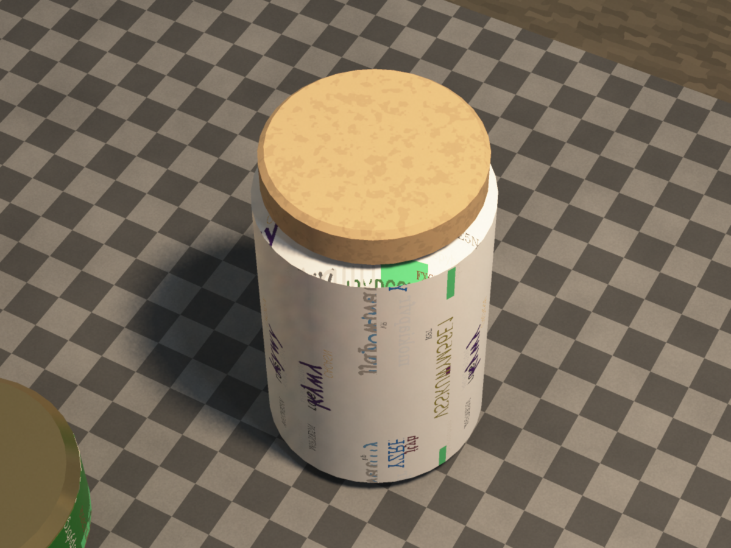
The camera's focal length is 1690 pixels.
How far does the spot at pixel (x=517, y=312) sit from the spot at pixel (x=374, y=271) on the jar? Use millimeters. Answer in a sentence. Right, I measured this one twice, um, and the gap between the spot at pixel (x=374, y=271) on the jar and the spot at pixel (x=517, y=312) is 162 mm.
The Euclidean distance from the spot at pixel (x=374, y=271) on the jar to the spot at pixel (x=517, y=312) measures 162 mm.
